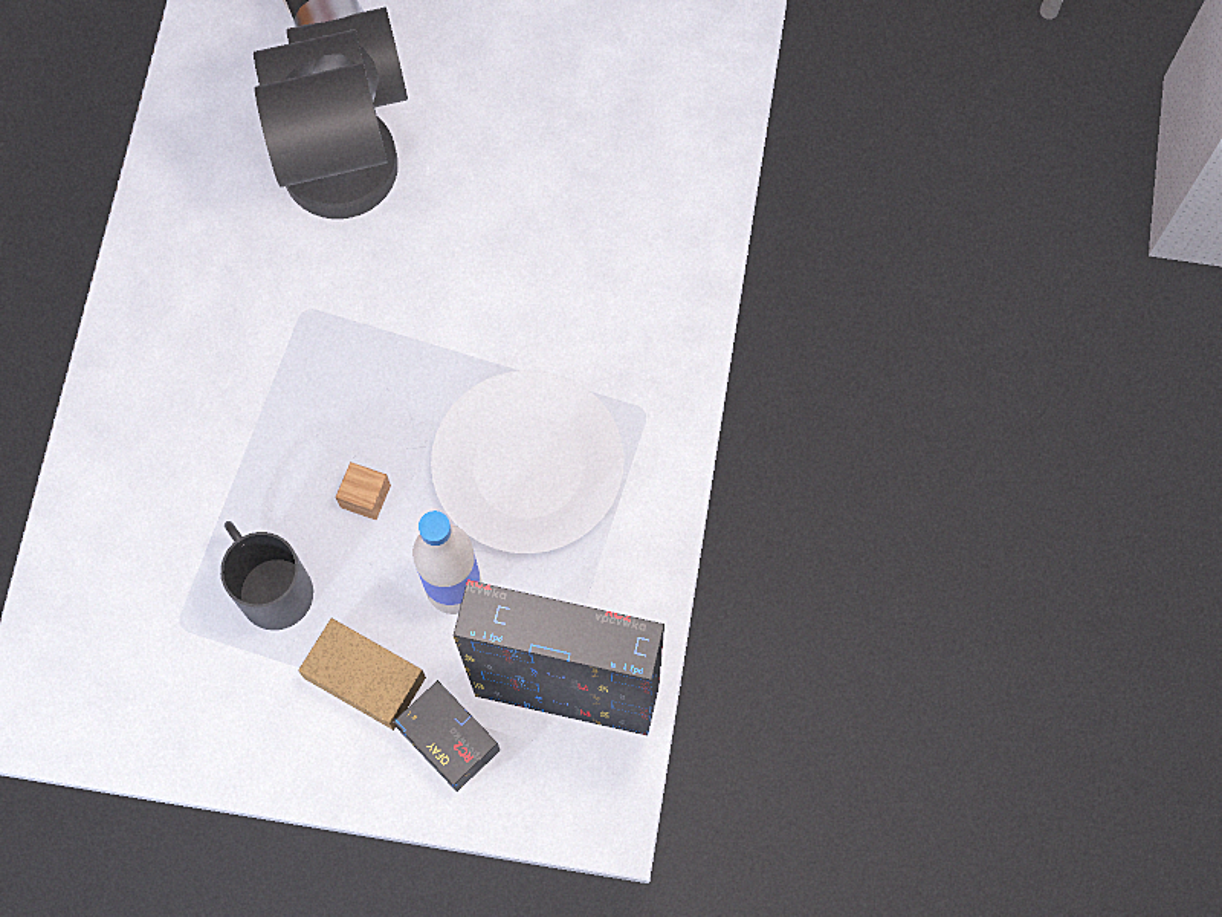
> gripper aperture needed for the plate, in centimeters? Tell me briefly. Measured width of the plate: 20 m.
It looks closer to 20 cm, so I'd double-check that 20 m.
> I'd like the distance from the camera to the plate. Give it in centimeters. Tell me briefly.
That's 210 cm.
